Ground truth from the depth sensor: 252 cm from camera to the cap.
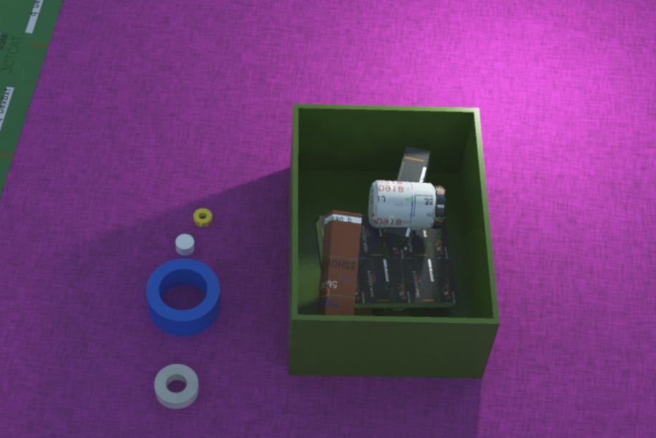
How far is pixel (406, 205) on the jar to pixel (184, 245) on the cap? 44 cm
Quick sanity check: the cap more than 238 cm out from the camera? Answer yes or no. Yes
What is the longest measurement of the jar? 14 cm
